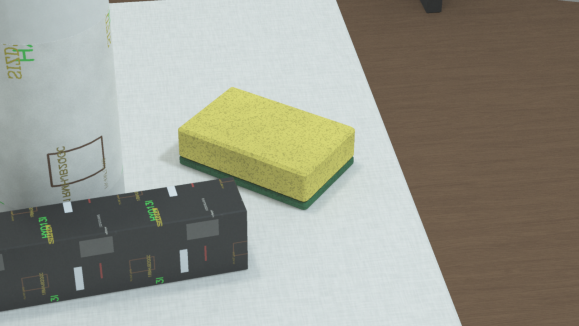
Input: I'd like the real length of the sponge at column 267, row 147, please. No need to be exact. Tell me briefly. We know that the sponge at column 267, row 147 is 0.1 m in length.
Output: 0.1 m end to end.
